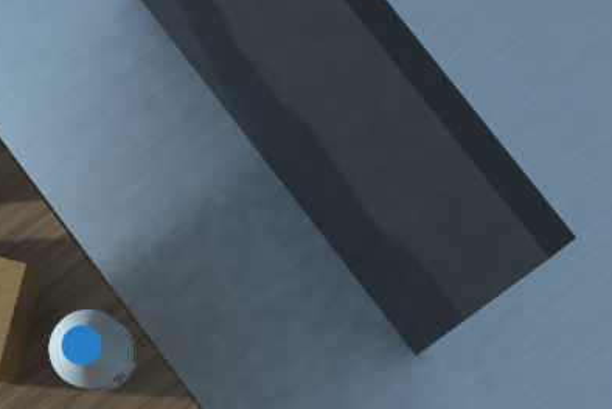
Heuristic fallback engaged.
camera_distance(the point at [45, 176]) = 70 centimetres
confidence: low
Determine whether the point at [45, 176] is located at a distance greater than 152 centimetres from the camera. Yes.
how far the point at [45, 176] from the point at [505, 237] Around 113 centimetres, point to point.
